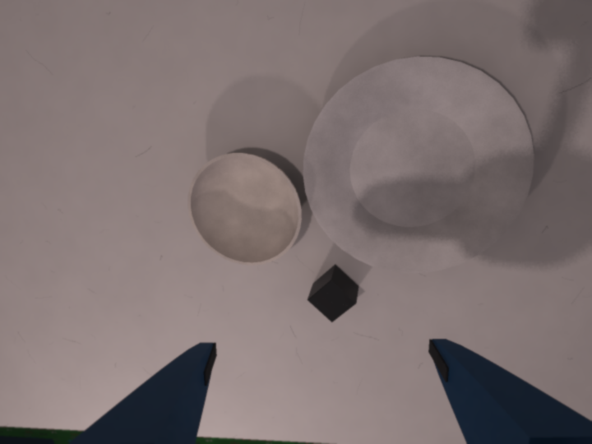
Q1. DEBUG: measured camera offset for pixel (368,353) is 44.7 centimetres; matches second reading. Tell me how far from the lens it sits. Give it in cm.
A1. 44.7

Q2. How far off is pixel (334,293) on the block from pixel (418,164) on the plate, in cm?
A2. 14.1

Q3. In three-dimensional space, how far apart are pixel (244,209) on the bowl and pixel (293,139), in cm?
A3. 8.6

